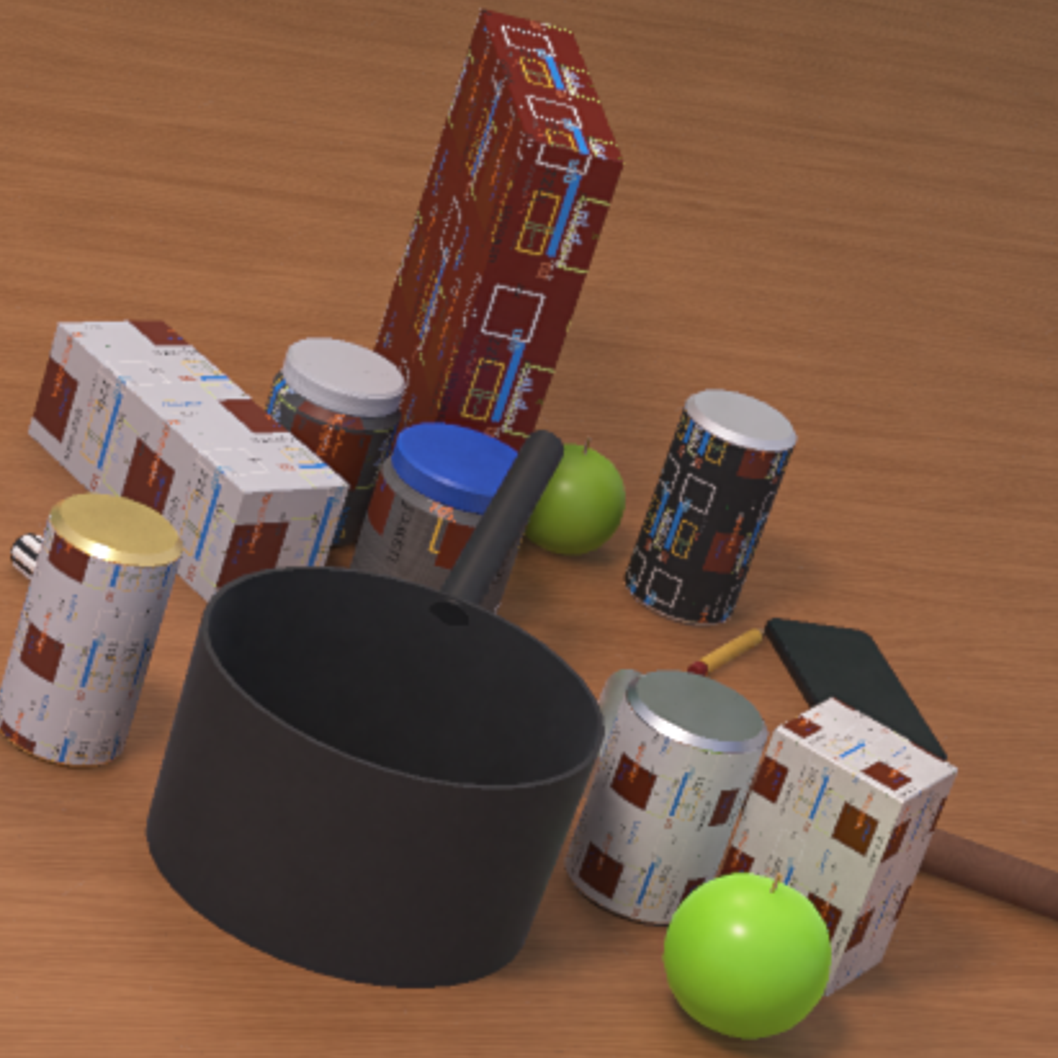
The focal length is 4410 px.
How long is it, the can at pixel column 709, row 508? The longest visible dimension of the can at pixel column 709, row 508 is 0.4 ft.
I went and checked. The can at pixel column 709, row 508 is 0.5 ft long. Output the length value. Along its longest axis, the can at pixel column 709, row 508 measures 0.5 ft.
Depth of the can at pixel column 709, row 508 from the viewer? Seen from the camera, the can at pixel column 709, row 508 lies at a depth of 9.2 ft.
